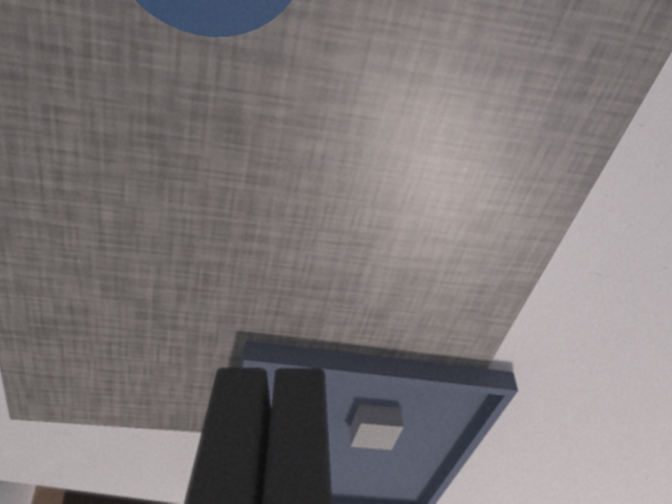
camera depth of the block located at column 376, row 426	41.2 centimetres.
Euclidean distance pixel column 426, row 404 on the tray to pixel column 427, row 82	21.3 centimetres.
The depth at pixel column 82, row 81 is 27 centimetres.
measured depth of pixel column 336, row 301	36.3 centimetres.
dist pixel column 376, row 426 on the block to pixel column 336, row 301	9.5 centimetres.
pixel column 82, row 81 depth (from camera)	27 centimetres.
